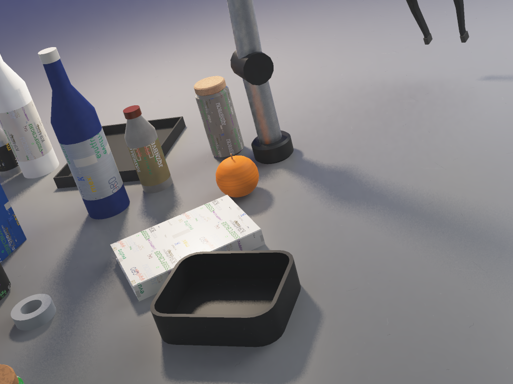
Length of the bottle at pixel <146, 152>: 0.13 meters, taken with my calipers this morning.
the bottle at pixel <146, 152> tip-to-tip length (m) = 0.13
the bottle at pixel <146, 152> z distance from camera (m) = 1.03
